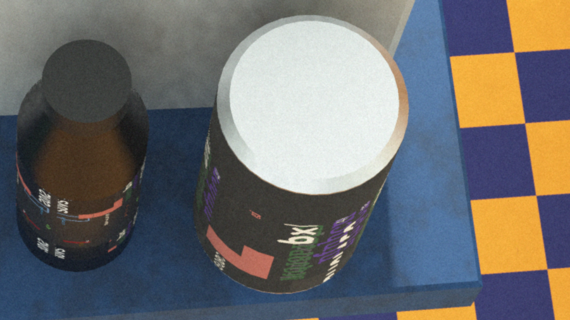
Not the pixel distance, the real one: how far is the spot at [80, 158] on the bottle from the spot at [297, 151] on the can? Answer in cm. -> 7.4 cm.
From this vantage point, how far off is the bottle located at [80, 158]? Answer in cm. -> 82.7 cm.
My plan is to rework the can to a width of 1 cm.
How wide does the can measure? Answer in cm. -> 6.4 cm.
